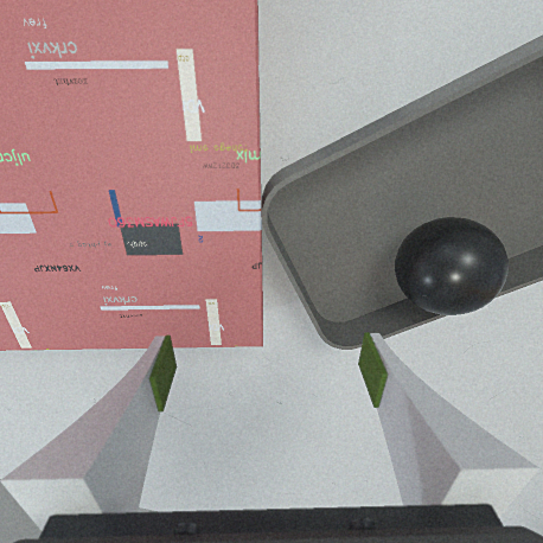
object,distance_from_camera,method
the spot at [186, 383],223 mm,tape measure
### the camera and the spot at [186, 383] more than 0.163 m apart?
yes

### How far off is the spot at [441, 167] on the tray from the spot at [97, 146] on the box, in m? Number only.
0.155

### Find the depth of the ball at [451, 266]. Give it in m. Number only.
0.132

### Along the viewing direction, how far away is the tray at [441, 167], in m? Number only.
0.155

